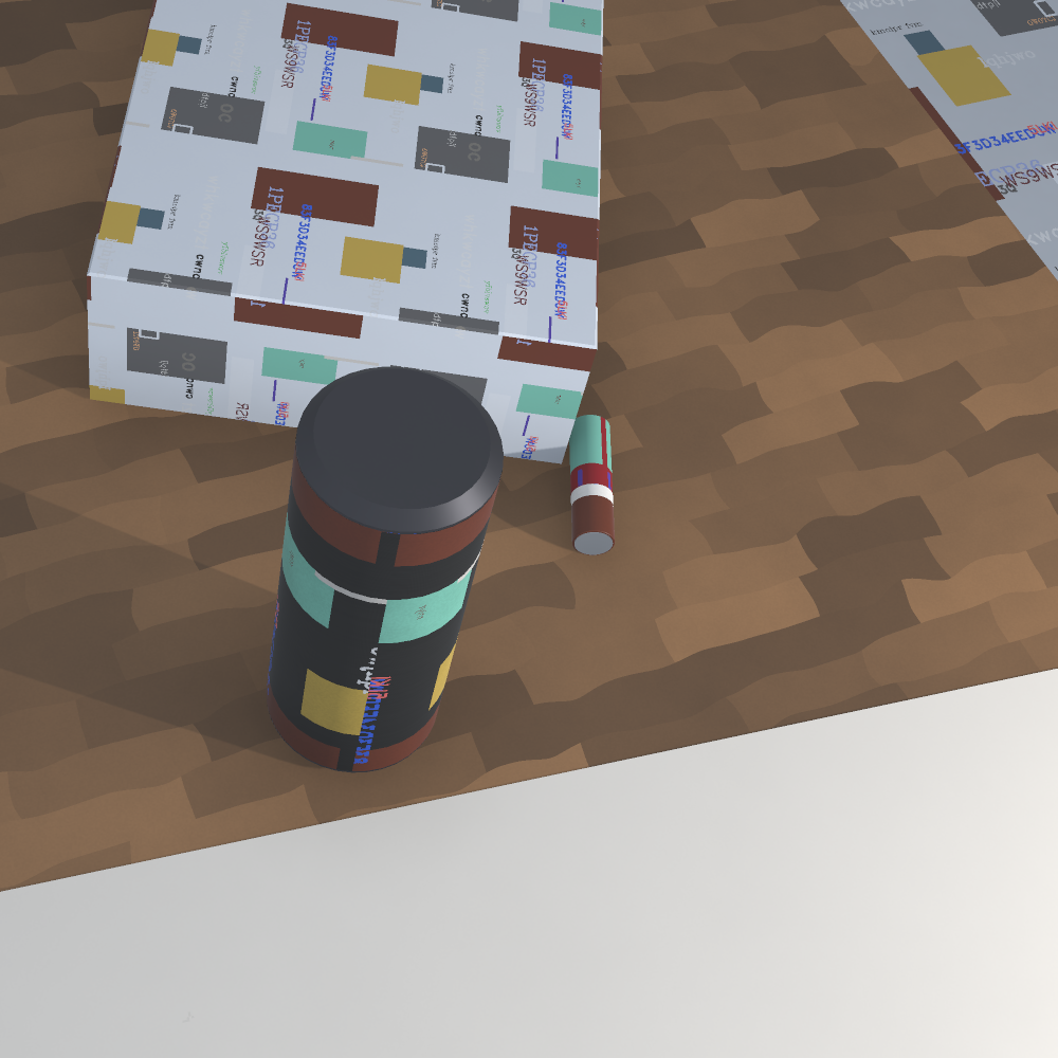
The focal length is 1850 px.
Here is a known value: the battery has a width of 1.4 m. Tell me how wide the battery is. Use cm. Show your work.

1.4 m can't be right, so I'll go by the picture.
Distance ≈ 62.4 cm
Endpoints: (570, 485), (611, 484)
Span in the image = √((611 − 570)² + (485 − 484)²) = 41 px
Physical span = distance × span in the image ÷ focal length = 62.4 × 41 ÷ 1850 = 1.4 cm
